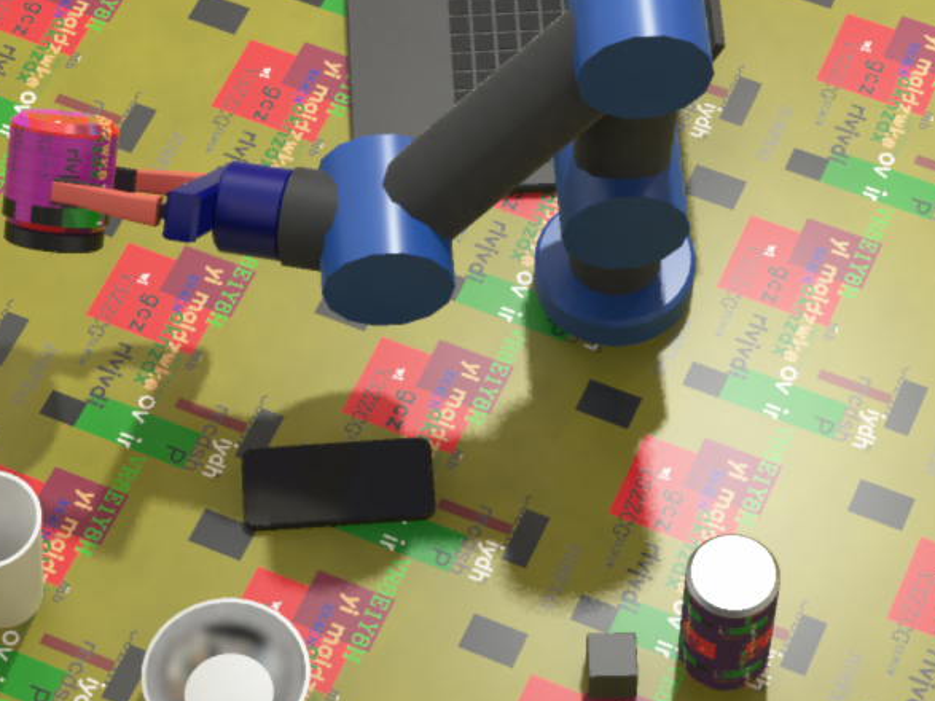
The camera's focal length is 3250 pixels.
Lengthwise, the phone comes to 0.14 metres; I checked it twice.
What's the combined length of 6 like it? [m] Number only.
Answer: 0.84
